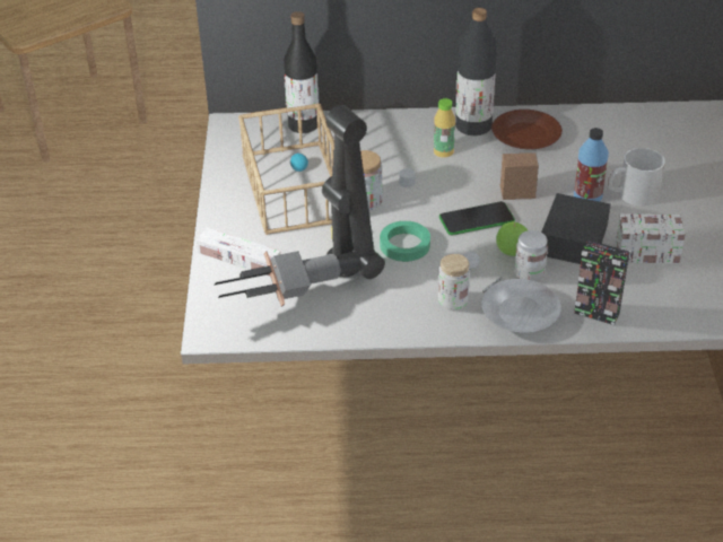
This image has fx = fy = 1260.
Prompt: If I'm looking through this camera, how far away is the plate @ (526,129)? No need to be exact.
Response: 3 meters

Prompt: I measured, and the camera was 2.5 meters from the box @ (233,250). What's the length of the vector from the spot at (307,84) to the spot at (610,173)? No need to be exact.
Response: 0.7 meters

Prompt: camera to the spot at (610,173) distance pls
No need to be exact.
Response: 2.7 meters

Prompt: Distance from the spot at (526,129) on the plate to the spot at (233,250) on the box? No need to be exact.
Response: 0.8 meters

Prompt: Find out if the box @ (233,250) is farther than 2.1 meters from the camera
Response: Yep

